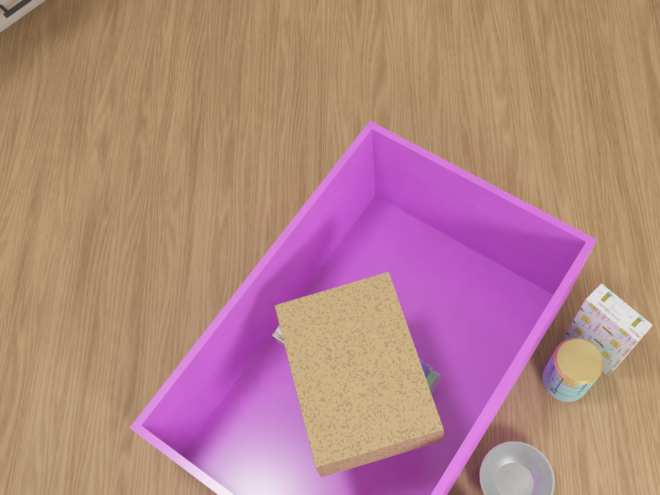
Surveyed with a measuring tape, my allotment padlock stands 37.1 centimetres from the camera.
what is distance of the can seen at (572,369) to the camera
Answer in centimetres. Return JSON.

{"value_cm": 117.6}

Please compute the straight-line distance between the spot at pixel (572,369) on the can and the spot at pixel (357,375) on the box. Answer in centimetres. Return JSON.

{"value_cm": 33.9}

